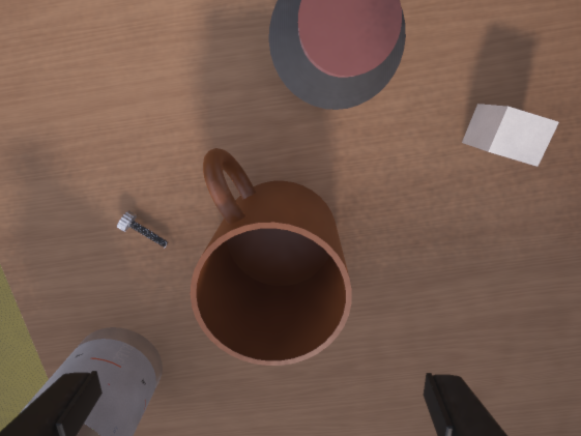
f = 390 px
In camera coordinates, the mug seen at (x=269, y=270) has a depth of 0.289 m.
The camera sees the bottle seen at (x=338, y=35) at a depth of 0.114 m.
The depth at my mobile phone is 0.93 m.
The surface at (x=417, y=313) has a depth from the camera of 0.301 m.
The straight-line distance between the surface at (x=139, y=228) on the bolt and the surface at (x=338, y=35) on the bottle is 0.21 m.
